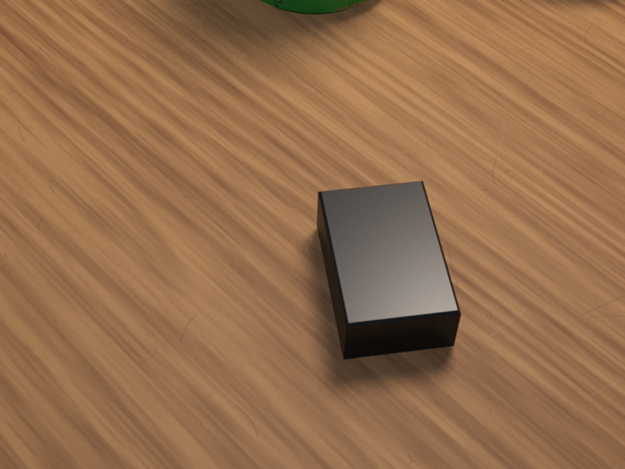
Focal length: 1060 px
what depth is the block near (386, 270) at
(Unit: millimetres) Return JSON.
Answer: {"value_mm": 359}
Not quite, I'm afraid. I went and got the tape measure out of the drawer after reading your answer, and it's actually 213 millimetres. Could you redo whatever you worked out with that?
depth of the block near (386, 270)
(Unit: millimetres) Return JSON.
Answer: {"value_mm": 213}
